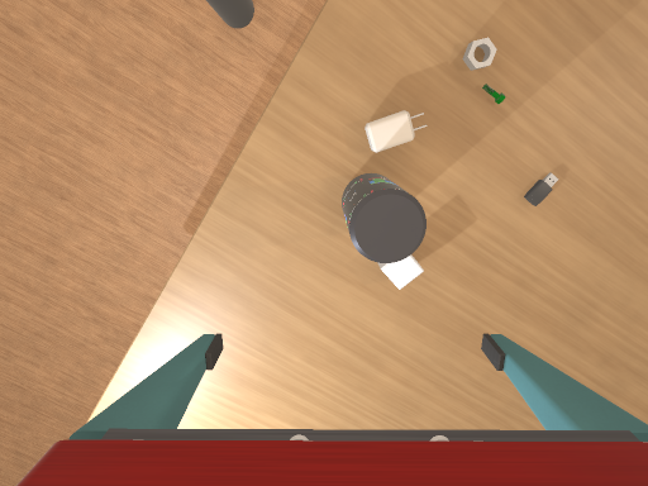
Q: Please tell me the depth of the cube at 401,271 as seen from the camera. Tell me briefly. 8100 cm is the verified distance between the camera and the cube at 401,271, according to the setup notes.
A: 8100 cm can't be right. It looks like about 40.5 cm.
